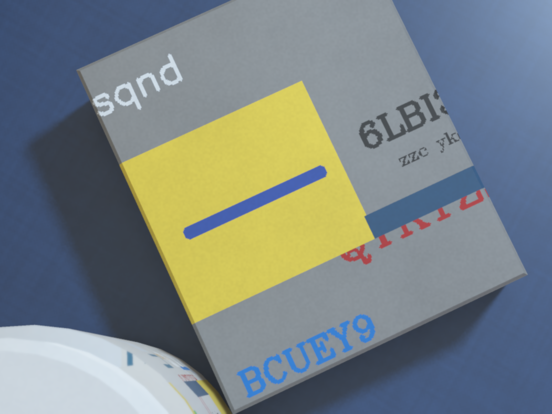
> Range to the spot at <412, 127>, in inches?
11 in
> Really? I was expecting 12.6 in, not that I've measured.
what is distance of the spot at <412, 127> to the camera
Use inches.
11 in
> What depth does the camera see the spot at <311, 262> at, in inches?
10.8 in
